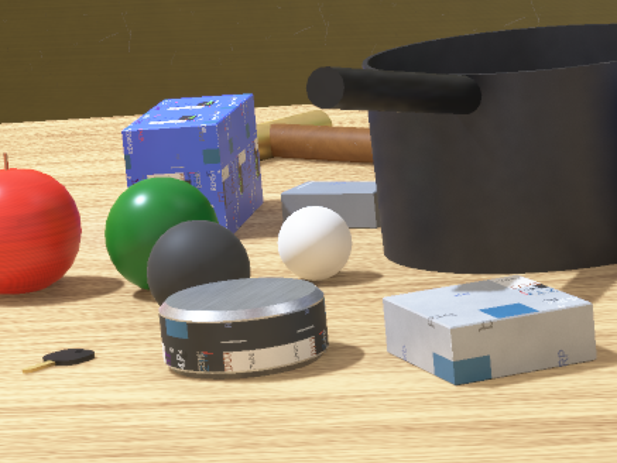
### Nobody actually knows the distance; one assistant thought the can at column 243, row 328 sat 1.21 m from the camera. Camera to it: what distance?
1.4 m.

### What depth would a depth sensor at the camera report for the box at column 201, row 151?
1.76 m.

